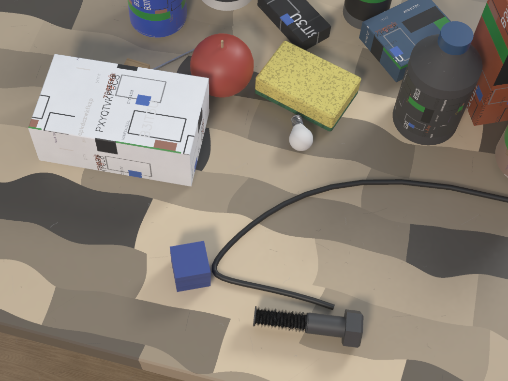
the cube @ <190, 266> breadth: 34 mm
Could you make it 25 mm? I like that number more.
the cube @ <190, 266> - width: 34 mm
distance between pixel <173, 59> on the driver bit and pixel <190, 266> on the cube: 269 mm
